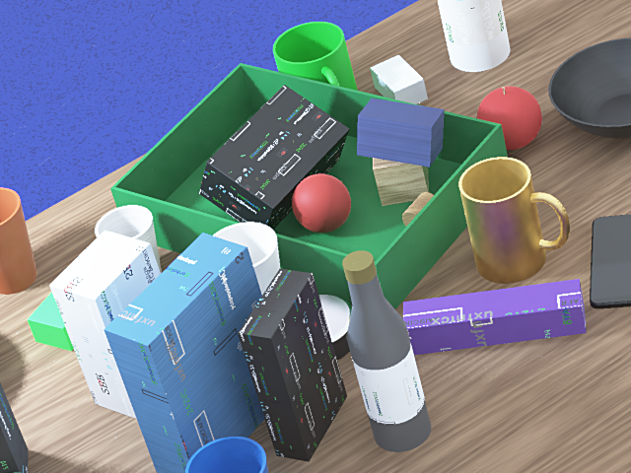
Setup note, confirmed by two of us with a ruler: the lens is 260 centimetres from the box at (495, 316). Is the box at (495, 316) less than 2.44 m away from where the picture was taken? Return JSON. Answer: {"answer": false}
